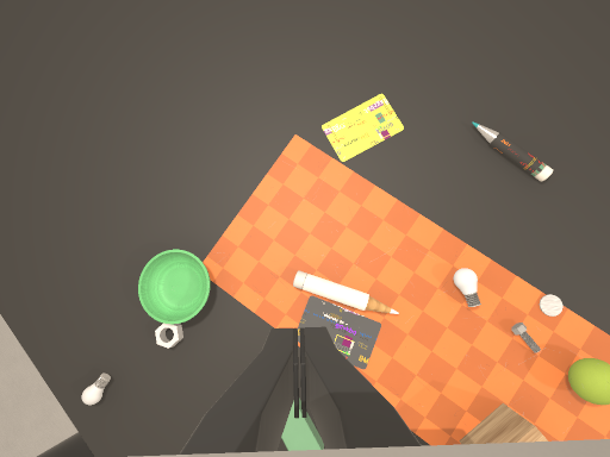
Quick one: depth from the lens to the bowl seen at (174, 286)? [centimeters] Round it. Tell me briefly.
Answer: The bowl seen at (174, 286) sits about 42 cm away.
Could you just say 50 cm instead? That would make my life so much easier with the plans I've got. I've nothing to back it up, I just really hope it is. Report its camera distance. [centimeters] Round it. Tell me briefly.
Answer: 42 cm from the camera.
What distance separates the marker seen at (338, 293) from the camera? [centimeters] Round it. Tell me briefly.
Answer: Its depth is about 39 cm.
